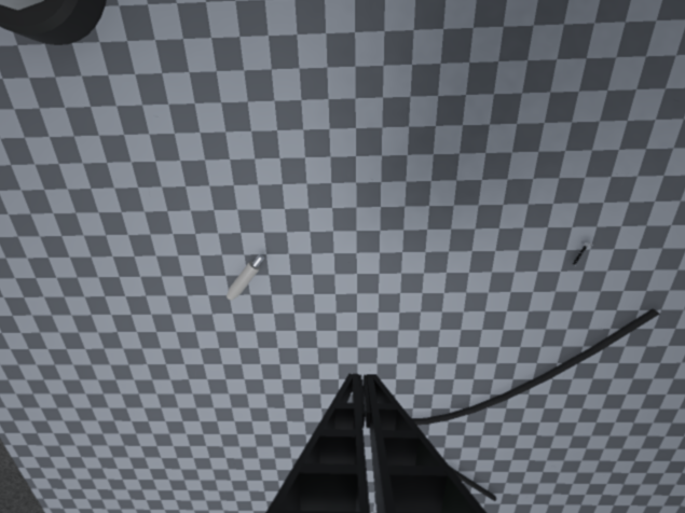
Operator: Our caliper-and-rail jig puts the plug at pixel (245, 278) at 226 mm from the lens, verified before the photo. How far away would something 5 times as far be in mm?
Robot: 1130
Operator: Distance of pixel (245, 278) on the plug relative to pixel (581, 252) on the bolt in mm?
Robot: 272
